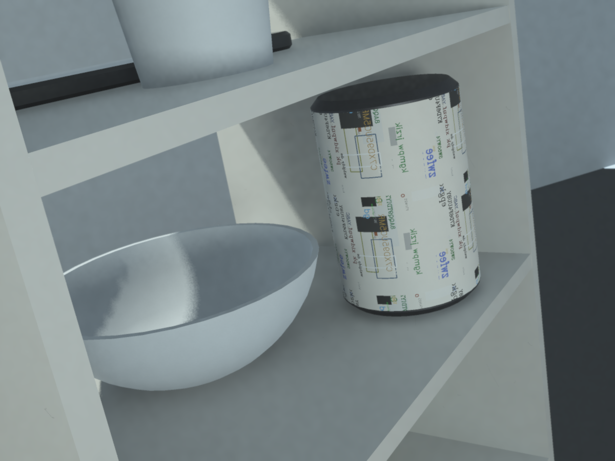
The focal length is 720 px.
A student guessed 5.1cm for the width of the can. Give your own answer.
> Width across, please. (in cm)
7.1cm or so.
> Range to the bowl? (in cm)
It's 40.1cm away.
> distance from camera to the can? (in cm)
Estimated at 33.6cm.
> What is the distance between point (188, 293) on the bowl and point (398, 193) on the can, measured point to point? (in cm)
Estimated: 13.7cm.
